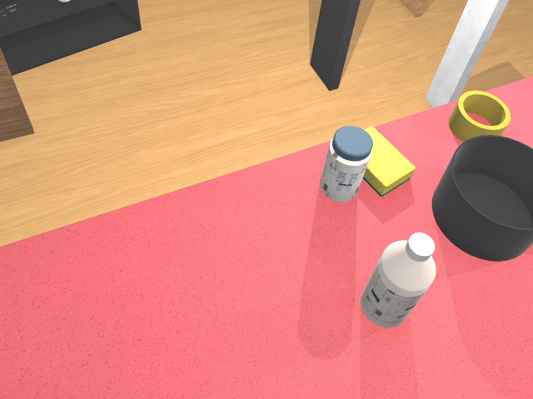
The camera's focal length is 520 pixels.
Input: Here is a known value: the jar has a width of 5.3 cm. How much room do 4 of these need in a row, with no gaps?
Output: 21.2 cm
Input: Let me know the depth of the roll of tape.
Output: 87.2 cm
